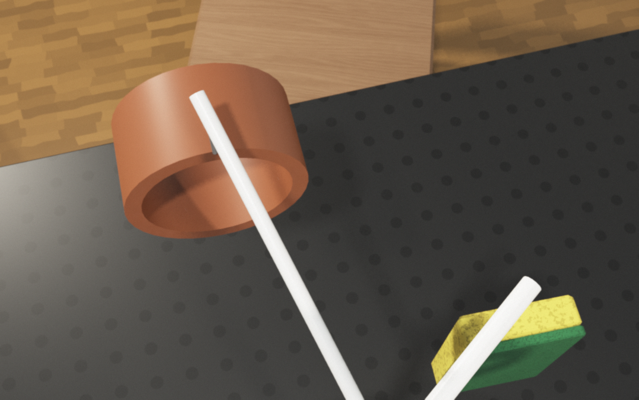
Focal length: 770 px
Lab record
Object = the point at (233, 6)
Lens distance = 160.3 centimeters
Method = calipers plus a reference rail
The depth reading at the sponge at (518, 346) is 49.1 centimeters.
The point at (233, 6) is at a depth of 160.3 centimeters.
